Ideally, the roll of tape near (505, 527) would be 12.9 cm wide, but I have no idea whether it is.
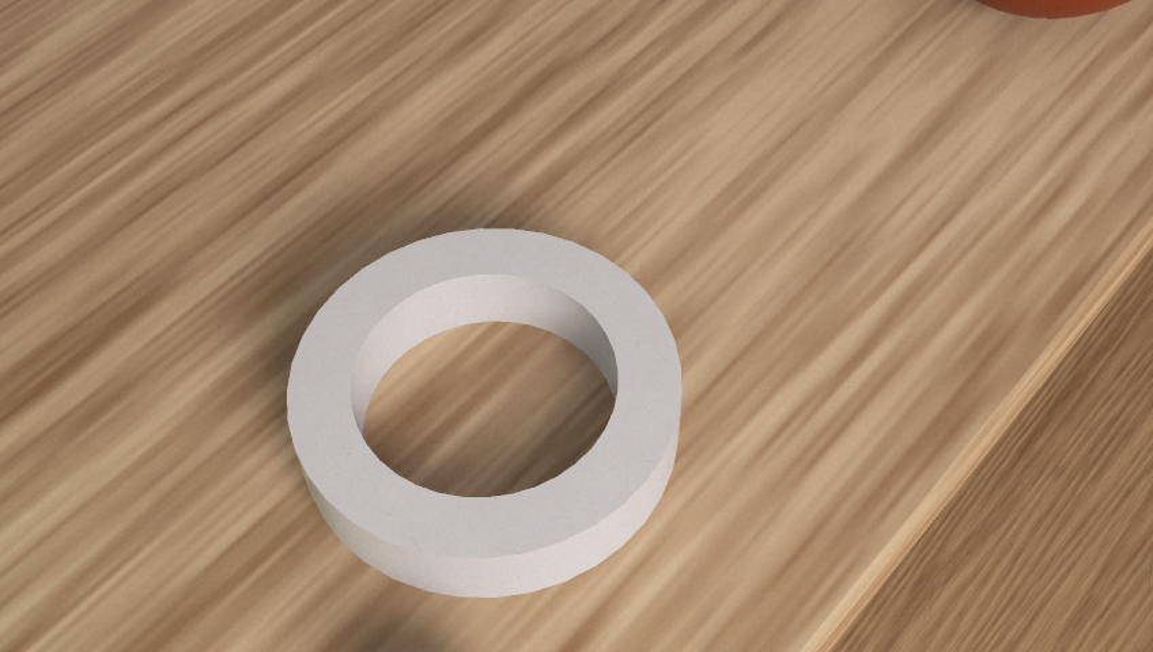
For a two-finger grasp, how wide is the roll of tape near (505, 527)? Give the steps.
Distance from the camera ≈ 38.2 cm
Opposite edges: (287, 412), (679, 412)
Apparent span = 679 − 287 = 392 px
Focal length ≈ 1370 px
True span = distance from the camera × apparent span ÷ focal length = 38.2 × 392 ÷ 1370 = 10.9 cm
